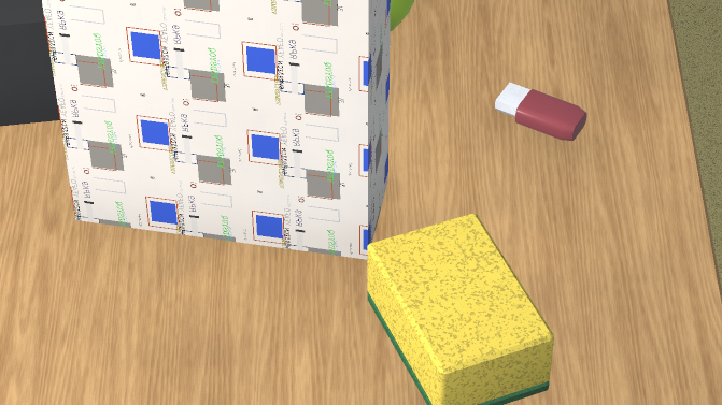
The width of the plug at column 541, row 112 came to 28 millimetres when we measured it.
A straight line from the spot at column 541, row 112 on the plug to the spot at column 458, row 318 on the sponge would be 247 millimetres long.
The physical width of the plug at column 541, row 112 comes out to 28 millimetres.
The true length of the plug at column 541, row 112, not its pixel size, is 67 millimetres.
